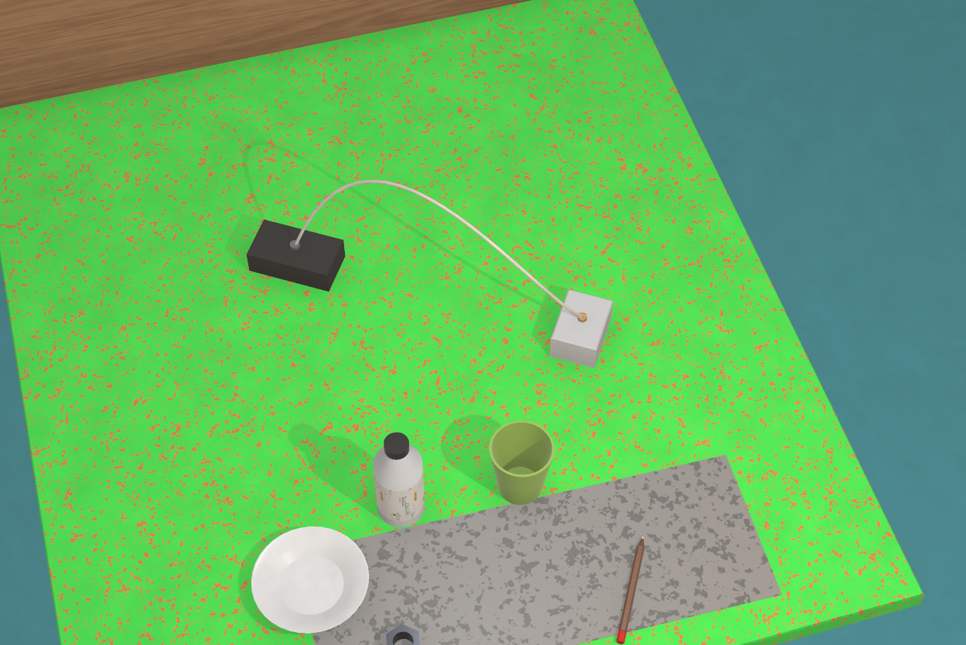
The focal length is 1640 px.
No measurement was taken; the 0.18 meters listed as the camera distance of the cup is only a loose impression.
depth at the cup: 2.07 meters
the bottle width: 0.06 meters
